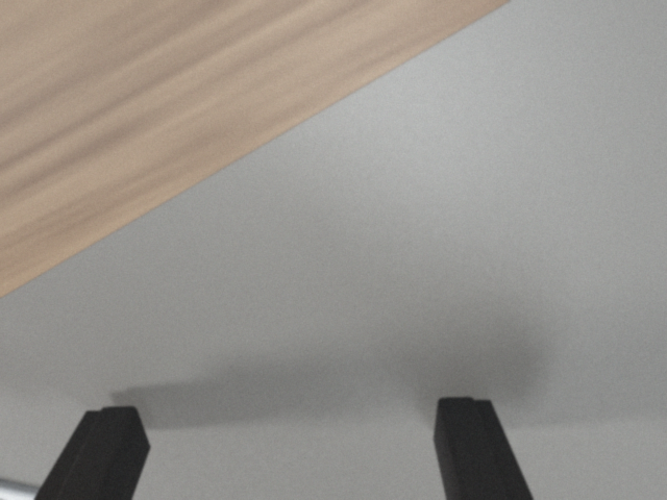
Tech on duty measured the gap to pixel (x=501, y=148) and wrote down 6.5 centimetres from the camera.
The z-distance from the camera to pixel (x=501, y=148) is 6.5 centimetres.
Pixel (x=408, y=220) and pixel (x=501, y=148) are 1.6 centimetres apart.
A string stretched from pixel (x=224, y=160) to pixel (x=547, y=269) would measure 5.2 centimetres.
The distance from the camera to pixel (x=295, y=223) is 7.2 centimetres.
